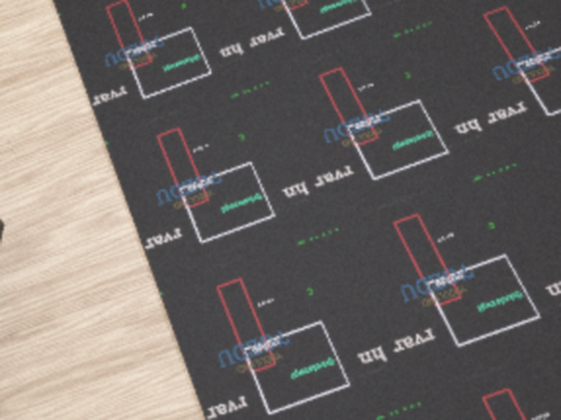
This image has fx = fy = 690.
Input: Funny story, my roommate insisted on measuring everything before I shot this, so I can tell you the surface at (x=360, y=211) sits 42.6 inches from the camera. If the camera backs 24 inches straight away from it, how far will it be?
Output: 66.6 inches
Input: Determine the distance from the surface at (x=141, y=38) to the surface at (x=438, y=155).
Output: 20.5 inches
